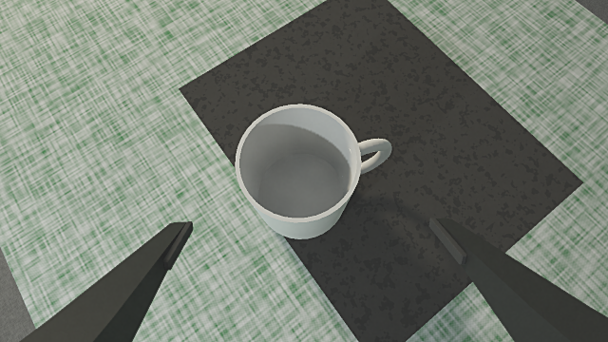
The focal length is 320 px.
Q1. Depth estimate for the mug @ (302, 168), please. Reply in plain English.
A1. The depth at the mug @ (302, 168) is 12.7 in.

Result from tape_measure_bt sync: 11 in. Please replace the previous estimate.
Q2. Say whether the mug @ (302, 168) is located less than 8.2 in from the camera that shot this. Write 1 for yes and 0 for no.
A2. 0

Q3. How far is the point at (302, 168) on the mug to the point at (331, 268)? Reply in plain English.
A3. The point at (302, 168) on the mug and the point at (331, 268) are 3.4 in apart.

